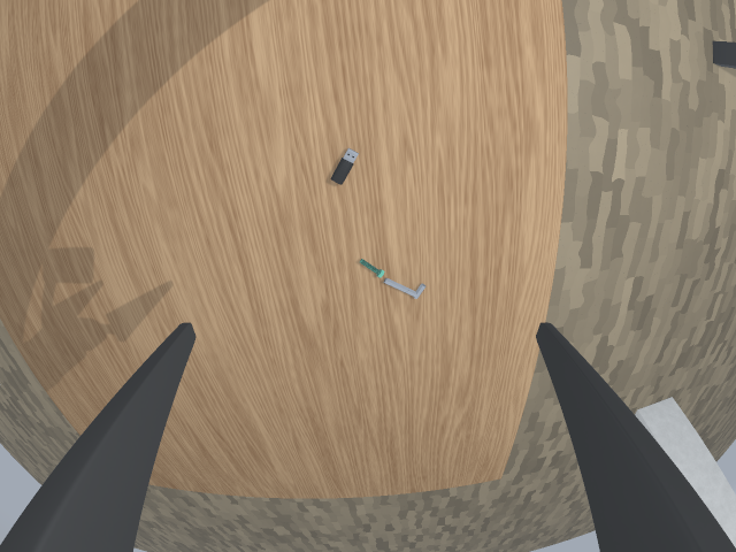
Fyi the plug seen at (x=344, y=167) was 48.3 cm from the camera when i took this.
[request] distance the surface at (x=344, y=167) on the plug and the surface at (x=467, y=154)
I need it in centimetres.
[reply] 17.9 cm.
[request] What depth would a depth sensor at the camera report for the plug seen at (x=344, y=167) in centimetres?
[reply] 48.3 cm.
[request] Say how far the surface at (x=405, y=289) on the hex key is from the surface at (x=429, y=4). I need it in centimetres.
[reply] 43.9 cm.
